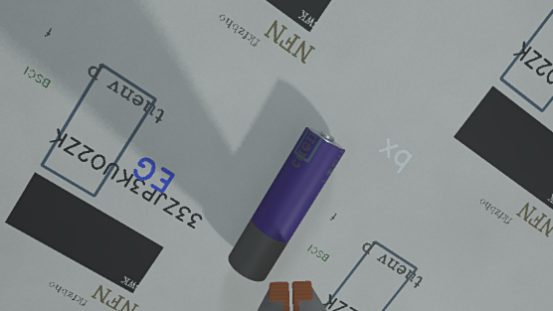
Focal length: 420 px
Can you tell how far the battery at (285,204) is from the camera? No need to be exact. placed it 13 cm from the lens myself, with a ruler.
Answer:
It's 13 cm away.
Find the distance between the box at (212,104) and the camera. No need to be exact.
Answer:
It's 14 cm away.
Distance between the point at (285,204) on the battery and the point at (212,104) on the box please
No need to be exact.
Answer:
I get 4 cm.
